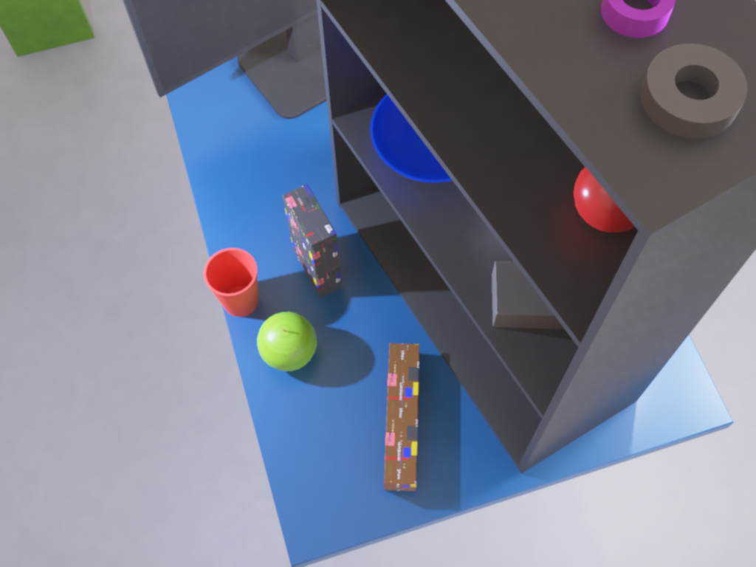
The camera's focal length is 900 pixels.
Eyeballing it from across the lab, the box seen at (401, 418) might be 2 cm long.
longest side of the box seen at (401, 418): 21 cm
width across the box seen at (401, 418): 4 cm
